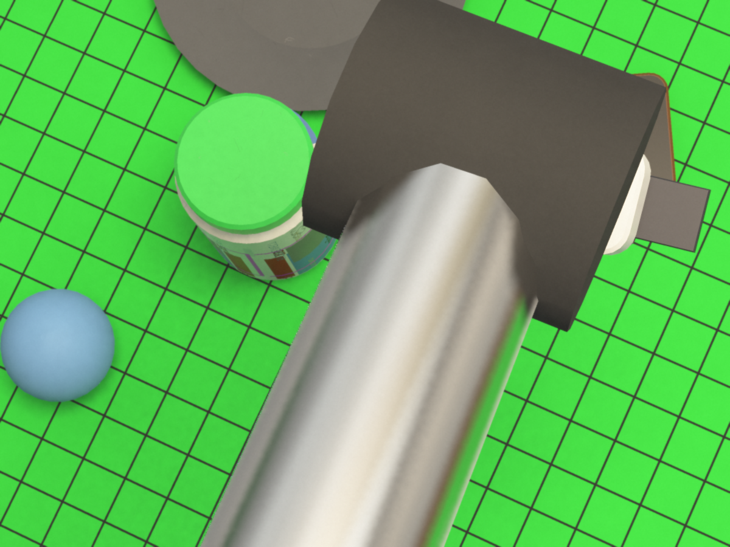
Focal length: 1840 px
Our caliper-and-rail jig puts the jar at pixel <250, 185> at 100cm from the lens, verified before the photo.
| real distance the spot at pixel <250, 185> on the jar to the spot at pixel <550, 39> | 25.3cm |
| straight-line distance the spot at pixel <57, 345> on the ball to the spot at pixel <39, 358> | 1.3cm |
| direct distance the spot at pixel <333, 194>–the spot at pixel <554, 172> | 6.7cm |
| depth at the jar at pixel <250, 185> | 100cm |
